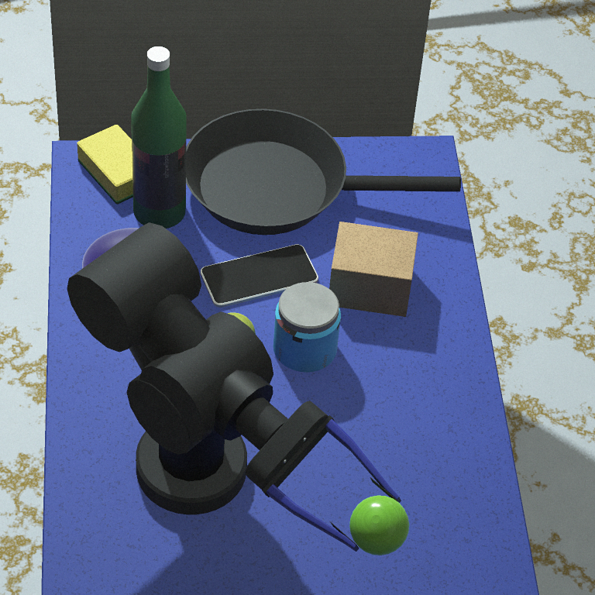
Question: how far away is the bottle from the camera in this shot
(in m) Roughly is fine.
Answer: 2.4 metres

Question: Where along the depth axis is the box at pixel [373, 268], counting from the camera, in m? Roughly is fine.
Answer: 2.4 metres

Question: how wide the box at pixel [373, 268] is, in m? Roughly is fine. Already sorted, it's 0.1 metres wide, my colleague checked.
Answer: 0.1 metres

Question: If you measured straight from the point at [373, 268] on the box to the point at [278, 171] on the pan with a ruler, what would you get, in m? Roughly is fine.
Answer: 0.3 metres

